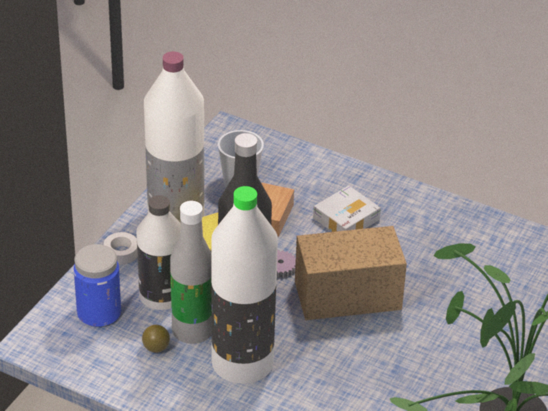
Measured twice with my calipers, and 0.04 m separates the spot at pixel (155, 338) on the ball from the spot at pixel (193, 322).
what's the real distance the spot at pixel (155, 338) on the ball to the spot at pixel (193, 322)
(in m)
0.04 m
